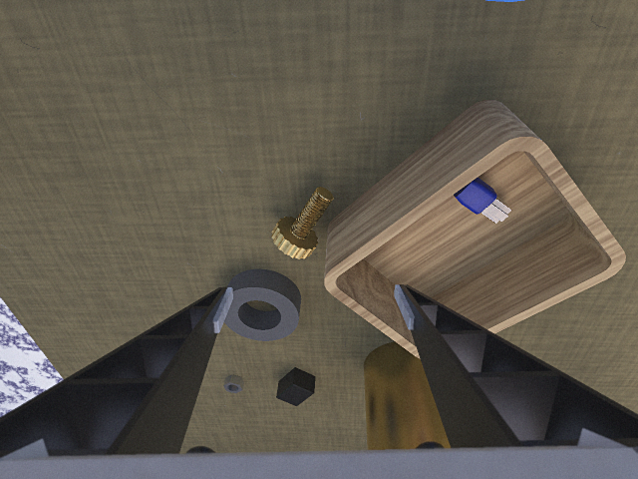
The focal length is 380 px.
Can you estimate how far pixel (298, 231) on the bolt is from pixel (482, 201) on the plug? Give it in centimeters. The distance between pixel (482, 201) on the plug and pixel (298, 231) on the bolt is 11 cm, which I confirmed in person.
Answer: I get 11 cm.
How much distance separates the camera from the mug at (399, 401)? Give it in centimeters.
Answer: It's 28.1 cm away.
